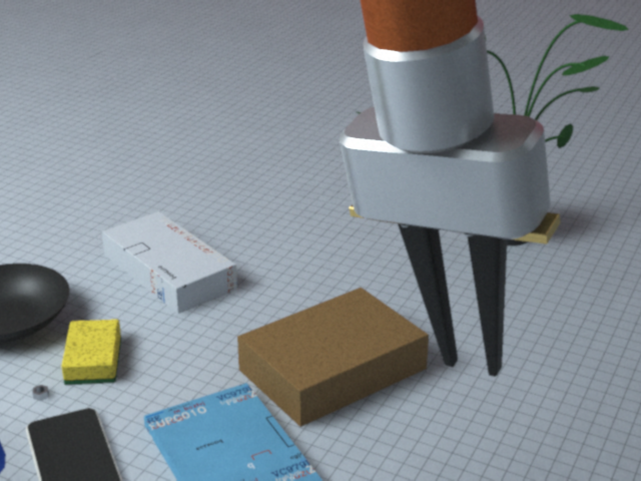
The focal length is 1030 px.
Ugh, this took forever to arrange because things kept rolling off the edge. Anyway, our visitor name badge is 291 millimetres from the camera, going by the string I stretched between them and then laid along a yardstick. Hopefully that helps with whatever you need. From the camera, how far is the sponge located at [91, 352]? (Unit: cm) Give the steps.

Actual size: about 6.1 cm
Edges: (64, 352), (119, 352)
Size in the image = 119 - 64 = 55 px
Distance = focal length * actual size / size in the image = 1030 * 6.1 / 55 = 114.2 cm
